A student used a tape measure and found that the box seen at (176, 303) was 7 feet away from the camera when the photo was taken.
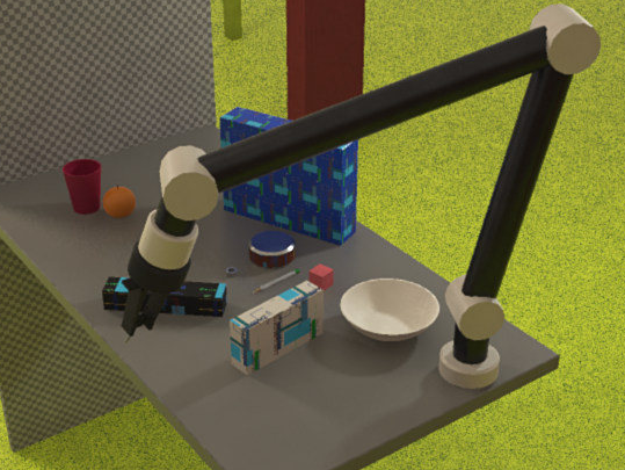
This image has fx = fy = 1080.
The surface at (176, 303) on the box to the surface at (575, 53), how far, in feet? 3 feet.
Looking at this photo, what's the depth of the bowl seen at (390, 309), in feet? 7.1 feet.
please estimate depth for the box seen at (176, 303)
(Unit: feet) 7 feet.
